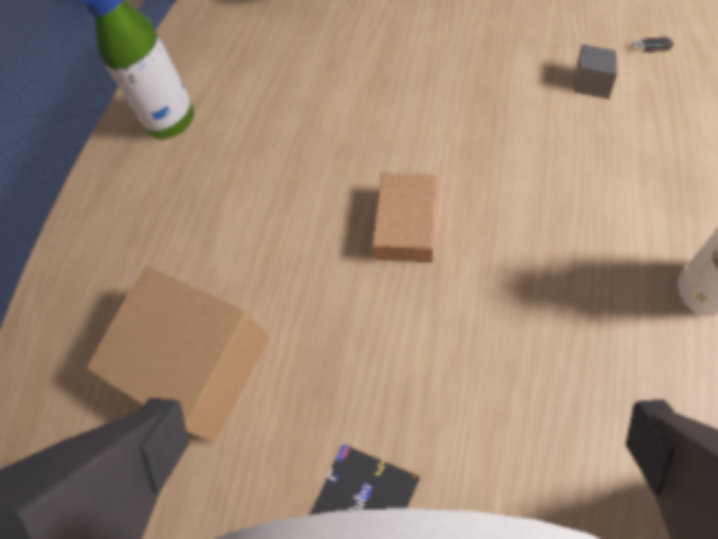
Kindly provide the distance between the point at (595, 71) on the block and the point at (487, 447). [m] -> 0.313 meters
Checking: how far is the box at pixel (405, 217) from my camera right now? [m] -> 0.37 meters
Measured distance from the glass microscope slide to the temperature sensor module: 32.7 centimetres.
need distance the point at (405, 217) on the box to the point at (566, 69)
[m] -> 0.228 meters
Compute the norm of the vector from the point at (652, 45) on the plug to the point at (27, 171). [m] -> 1.65 meters
